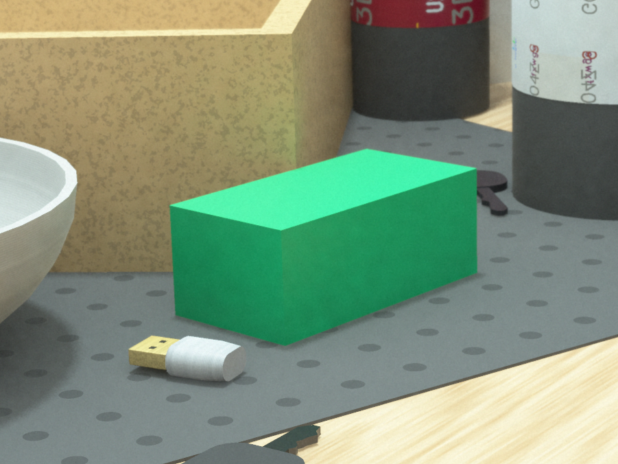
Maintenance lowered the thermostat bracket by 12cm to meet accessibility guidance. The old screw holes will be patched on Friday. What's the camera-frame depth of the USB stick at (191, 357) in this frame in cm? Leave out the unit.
48.3
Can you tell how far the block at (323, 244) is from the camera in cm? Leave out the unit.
51.6
